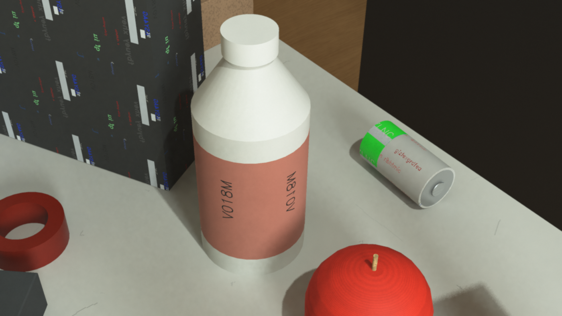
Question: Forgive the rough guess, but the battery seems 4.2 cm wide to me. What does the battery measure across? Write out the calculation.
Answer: Depth ≈ 49.9 cm
Opposite edges: (391, 182), (421, 144)
Size in the image = √((421 − 391)² + (182 − 144)²) = 48 px
Focal length ≈ 740 px
True size = depth × size in the image / focal length = 49.9 × 48 / 740 = 3.2 cm
